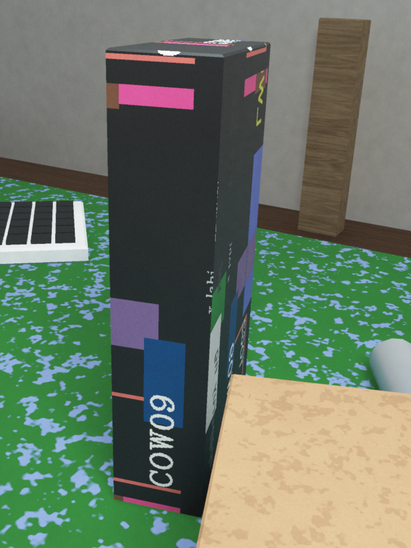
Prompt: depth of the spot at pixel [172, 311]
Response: 22.8 centimeters or so.

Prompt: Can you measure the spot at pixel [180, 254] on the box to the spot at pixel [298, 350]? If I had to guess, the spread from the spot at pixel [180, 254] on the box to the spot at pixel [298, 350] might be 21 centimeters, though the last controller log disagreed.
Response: The distance is about 19.5 centimeters.

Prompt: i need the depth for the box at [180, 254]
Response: Depth: 22 centimeters.

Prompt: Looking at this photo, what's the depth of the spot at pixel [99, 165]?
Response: The spot at pixel [99, 165] sits about 358.5 centimeters away.

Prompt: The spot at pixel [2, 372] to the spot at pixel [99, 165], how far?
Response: roughly 333 centimeters

